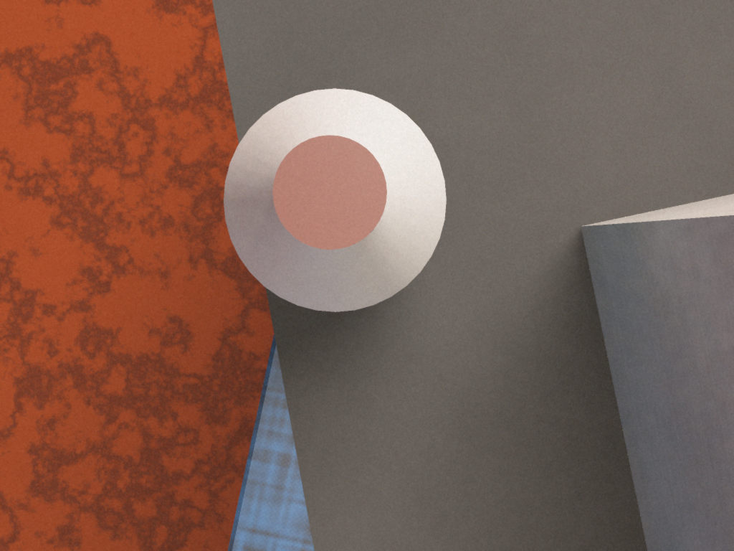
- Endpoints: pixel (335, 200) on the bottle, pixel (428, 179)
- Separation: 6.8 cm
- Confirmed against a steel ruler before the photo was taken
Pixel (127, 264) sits 149.6 cm from the camera.
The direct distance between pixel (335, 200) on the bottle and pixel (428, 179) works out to 6.8 cm.
